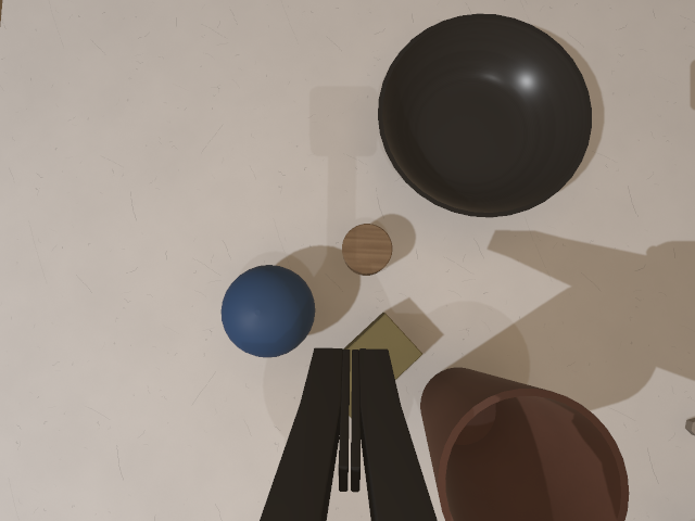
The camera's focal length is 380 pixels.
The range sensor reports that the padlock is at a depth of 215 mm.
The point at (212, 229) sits 268 mm from the camera.
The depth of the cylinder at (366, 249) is 240 mm.
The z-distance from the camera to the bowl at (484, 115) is 268 mm.
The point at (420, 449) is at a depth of 251 mm.
